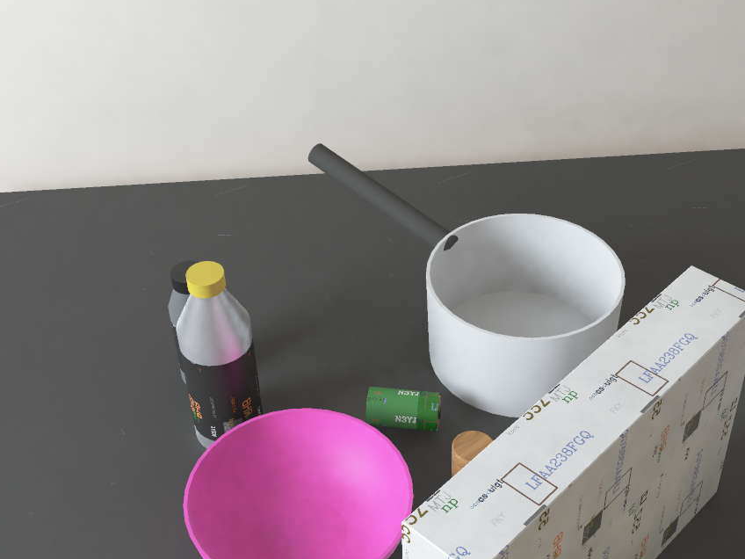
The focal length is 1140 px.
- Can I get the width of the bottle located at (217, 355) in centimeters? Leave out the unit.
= 5.8
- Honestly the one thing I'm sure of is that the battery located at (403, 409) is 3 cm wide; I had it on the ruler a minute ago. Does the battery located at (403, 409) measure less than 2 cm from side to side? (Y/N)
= N.
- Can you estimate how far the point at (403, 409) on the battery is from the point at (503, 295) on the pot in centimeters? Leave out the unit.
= 18.6
